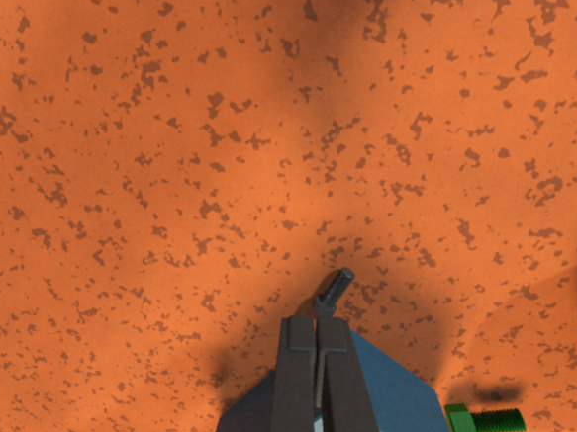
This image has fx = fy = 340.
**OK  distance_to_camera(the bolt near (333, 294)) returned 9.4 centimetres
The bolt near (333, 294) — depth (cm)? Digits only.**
9.4

